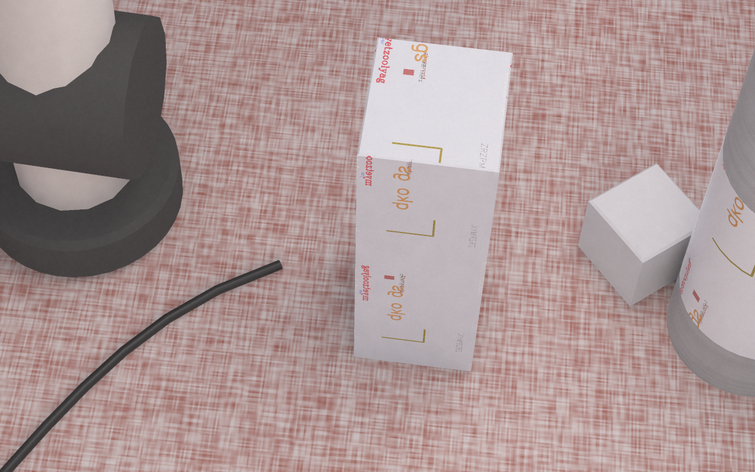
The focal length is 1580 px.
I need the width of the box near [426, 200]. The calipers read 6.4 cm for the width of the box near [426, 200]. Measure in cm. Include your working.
Actual size: about 6.4 cm, as given
Answer: 6.4 cm
